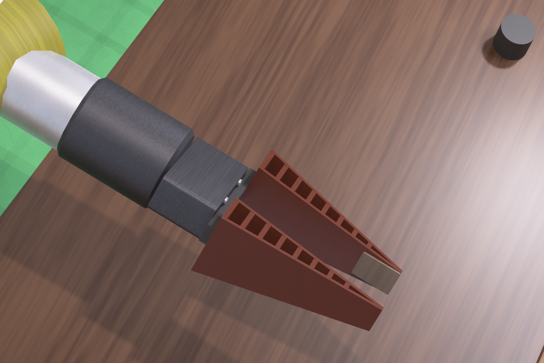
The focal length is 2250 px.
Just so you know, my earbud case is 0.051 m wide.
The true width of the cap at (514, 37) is 0.03 m.
